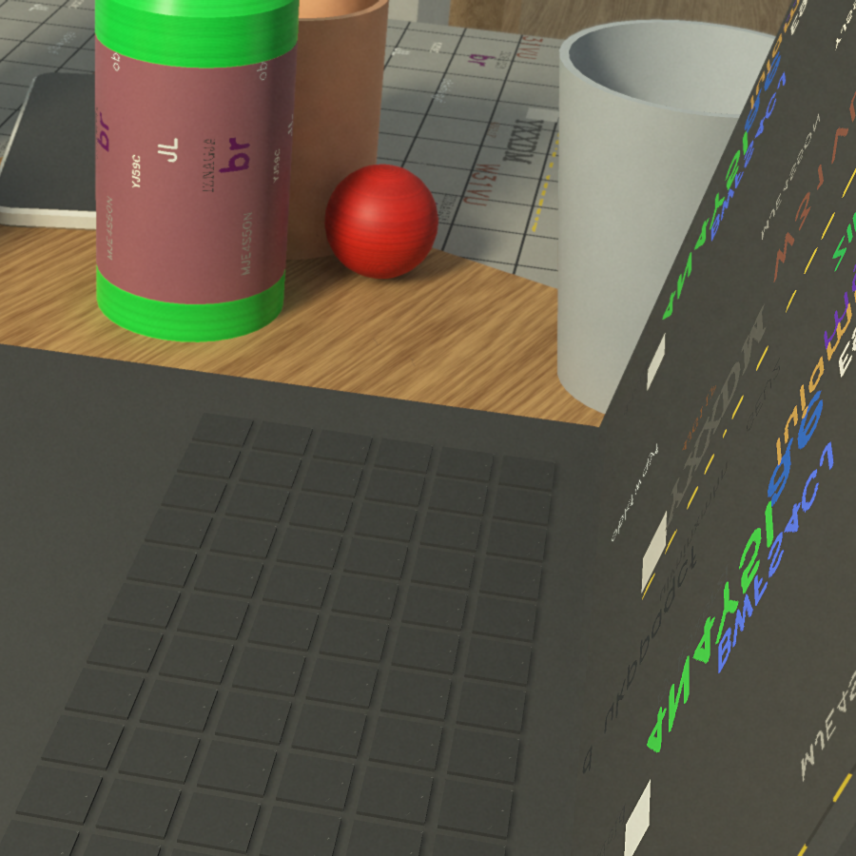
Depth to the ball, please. roughly 0.66 m
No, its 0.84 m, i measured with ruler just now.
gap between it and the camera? 0.84 m
